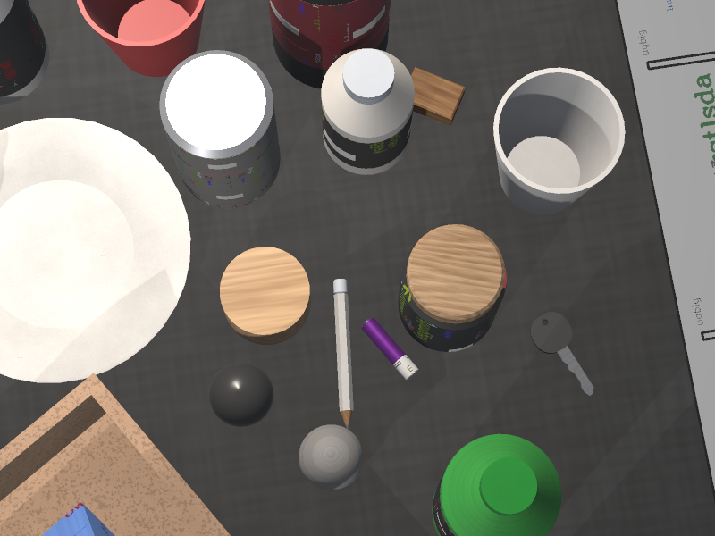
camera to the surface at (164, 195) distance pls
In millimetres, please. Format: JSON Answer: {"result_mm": 1112}
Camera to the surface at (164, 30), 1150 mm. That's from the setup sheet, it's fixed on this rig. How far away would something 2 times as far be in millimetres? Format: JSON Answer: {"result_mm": 2300}
